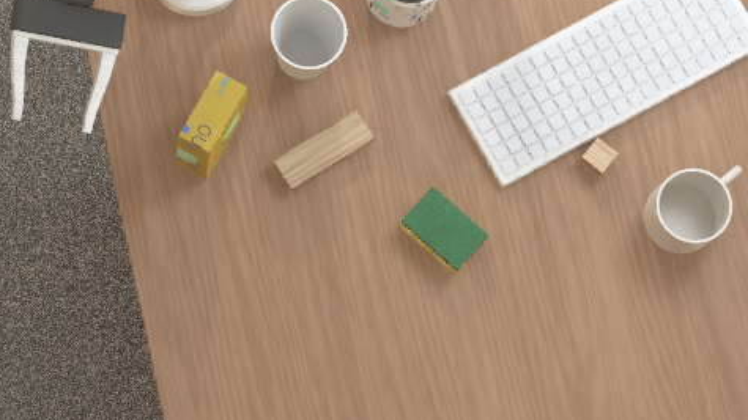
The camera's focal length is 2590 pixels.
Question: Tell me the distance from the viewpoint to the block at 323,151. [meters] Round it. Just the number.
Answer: 3

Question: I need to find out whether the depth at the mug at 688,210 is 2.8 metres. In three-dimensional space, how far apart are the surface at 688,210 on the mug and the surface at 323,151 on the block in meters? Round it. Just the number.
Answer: 0.4

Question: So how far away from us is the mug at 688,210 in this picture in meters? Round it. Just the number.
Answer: 3

